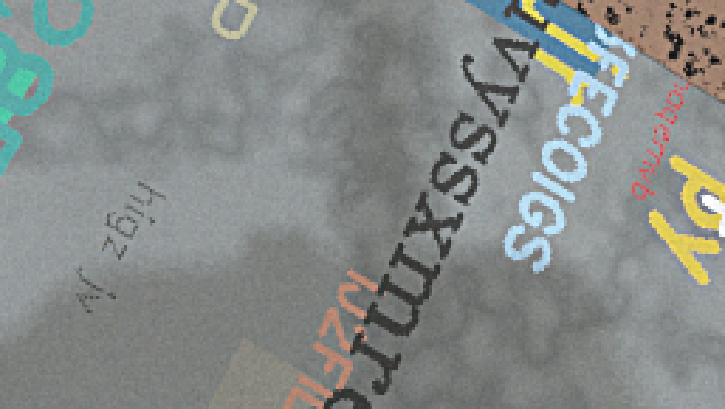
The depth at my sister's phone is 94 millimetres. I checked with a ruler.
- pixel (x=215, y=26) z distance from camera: 238 millimetres.
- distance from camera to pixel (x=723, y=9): 1118 millimetres.
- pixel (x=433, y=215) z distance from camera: 245 millimetres.
